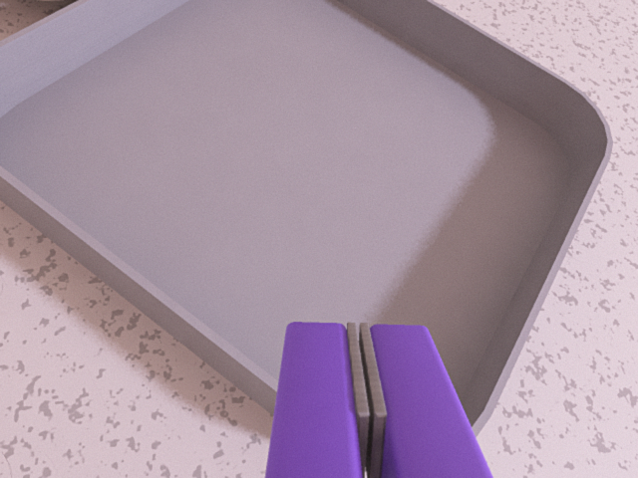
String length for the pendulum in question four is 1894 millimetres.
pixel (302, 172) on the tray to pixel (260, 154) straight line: 22 millimetres
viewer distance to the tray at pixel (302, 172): 241 millimetres
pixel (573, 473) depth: 197 millimetres
